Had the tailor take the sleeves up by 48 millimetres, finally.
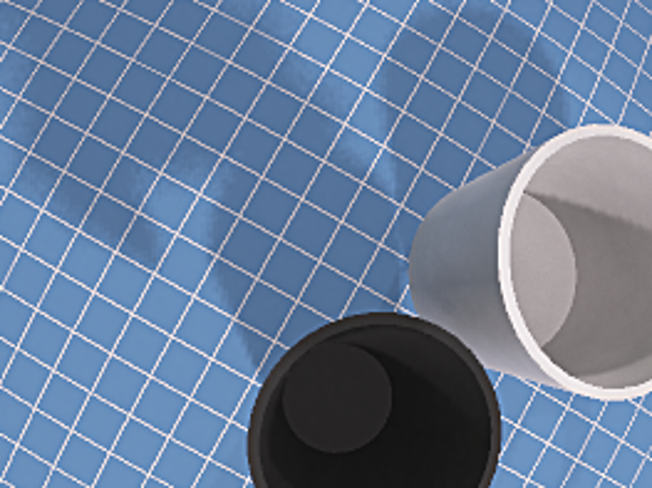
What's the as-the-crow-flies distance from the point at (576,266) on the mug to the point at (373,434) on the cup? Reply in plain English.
That's roughly 105 millimetres.
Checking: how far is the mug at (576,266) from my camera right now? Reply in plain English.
That's 237 millimetres.
